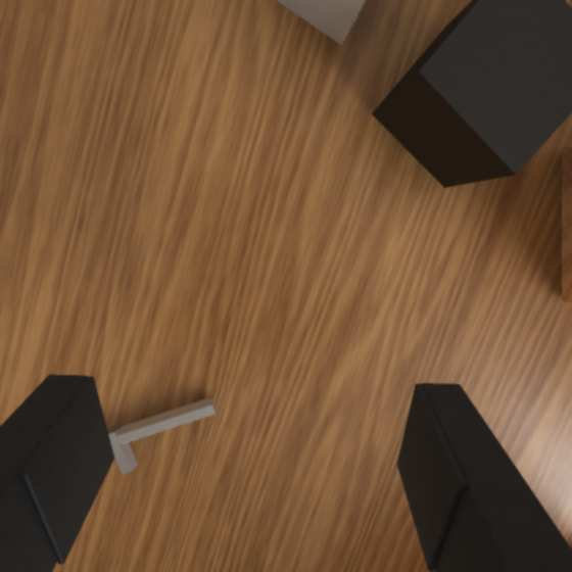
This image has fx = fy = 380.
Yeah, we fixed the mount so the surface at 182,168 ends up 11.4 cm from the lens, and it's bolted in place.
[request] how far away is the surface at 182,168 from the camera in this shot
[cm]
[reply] The stated value is 11.4 cm.
